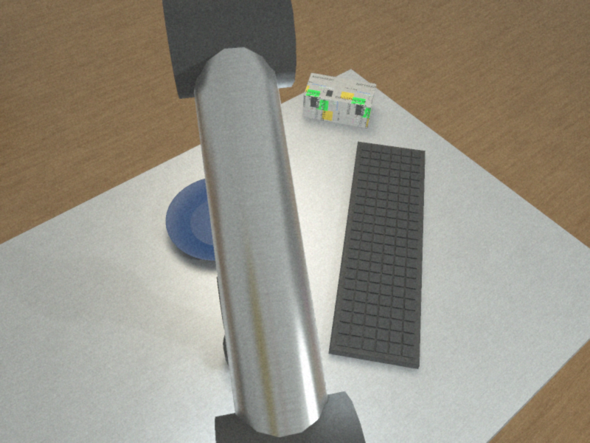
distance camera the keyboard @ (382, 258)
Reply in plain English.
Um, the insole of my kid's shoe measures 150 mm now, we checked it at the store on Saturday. Around 847 mm.
